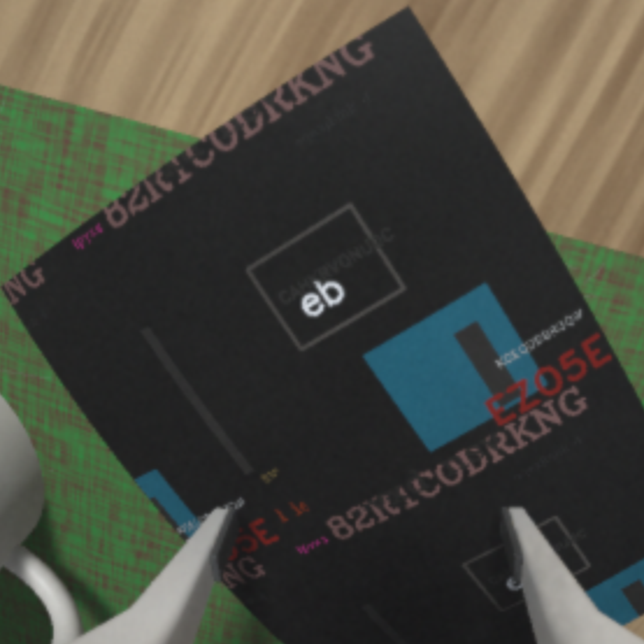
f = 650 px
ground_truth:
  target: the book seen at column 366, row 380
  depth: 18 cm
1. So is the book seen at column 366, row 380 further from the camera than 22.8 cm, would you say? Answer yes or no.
no
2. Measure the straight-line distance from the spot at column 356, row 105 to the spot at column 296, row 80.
approximately 1.7 cm
